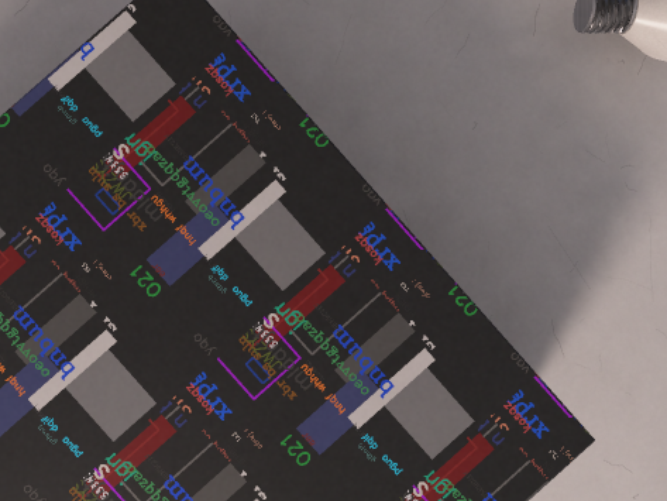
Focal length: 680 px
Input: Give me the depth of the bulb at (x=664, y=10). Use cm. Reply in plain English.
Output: Around 26.8 centimeters.
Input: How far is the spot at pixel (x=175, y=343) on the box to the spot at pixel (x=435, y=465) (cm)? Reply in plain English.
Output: The distance is about 9.2 centimeters.
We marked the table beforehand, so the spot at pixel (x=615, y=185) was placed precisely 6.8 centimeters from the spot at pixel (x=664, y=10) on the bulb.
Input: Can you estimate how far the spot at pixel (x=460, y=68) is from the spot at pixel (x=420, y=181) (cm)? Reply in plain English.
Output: Straight line: 4.9 centimeters.
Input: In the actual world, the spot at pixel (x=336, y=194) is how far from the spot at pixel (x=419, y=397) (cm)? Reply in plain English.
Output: 7.1 centimeters
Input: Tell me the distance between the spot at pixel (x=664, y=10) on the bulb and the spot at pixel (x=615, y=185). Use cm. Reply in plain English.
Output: You said it's 6.8 centimeters.
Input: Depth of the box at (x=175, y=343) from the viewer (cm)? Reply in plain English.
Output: It's 21.1 centimeters away.
